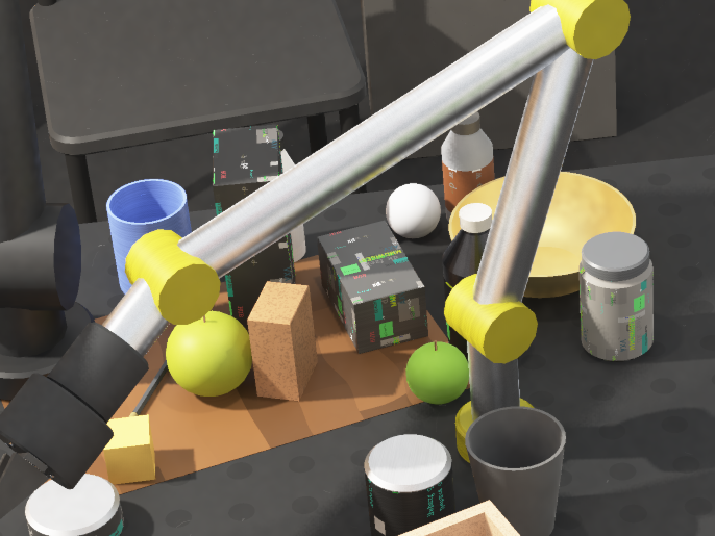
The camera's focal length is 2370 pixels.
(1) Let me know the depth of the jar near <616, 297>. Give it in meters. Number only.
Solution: 2.21
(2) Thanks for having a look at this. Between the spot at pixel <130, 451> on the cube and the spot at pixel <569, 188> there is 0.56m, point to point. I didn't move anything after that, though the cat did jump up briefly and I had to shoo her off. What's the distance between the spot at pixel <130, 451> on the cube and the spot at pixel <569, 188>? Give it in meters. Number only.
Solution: 0.56
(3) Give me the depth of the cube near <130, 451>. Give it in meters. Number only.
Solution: 2.15
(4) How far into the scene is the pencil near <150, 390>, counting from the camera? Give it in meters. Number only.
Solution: 2.27
